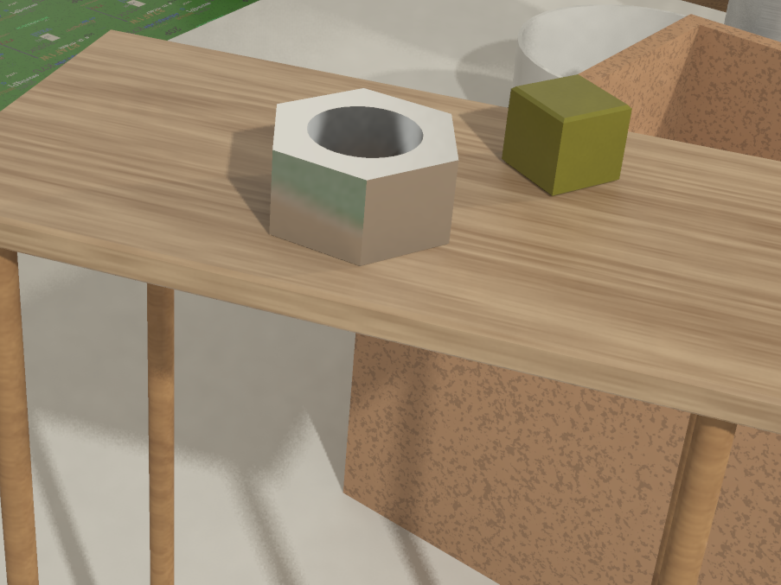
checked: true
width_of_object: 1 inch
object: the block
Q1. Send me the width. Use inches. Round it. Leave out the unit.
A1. 1

